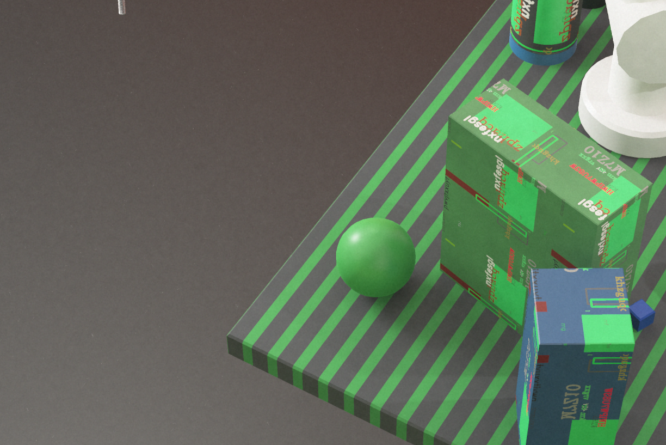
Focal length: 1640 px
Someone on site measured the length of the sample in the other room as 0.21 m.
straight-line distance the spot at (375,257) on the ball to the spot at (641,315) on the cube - 0.24 m
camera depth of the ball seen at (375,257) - 1.42 m
